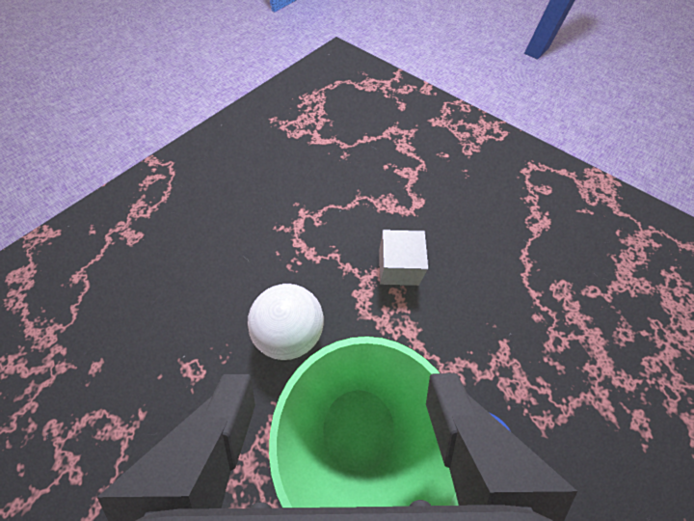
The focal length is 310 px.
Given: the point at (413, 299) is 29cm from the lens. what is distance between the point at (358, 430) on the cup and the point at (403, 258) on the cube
It comes to 14.1cm.

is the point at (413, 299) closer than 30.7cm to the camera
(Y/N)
Y

